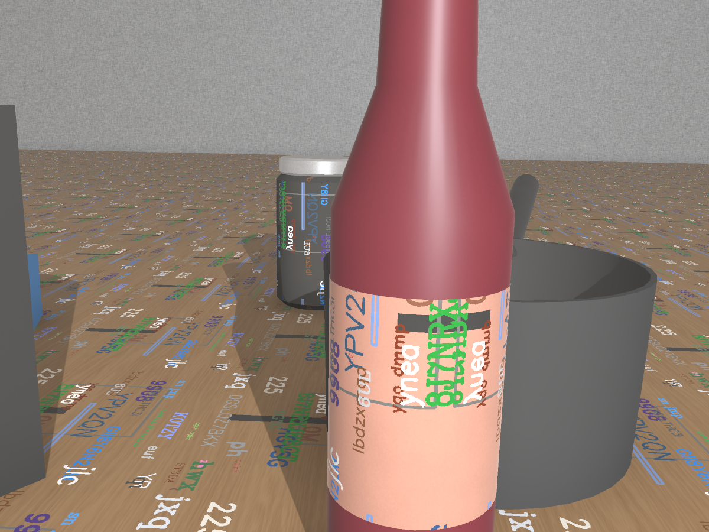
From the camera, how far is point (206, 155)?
342.7 centimeters

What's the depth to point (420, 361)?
20 centimeters

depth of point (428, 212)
19.2 centimeters

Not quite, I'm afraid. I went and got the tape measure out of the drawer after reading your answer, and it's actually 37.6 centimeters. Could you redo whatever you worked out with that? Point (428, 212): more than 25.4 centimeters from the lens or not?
Yes

